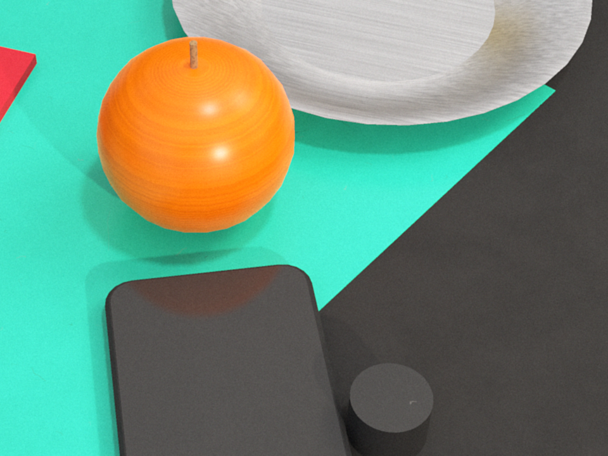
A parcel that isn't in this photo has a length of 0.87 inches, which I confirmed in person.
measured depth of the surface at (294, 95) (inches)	20.1
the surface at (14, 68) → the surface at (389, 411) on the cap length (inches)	8.4
